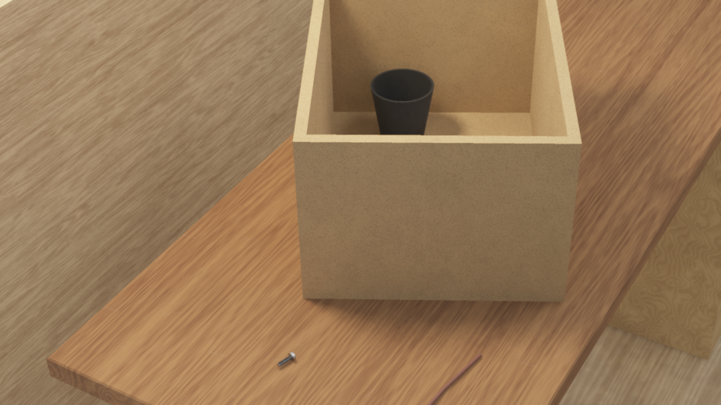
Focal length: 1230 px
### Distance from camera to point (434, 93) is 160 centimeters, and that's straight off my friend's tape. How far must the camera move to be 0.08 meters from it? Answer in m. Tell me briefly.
It works out to 1.52 meters.

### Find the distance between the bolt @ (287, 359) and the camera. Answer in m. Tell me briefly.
The camera is separated from the bolt @ (287, 359) by 1.26 meters.

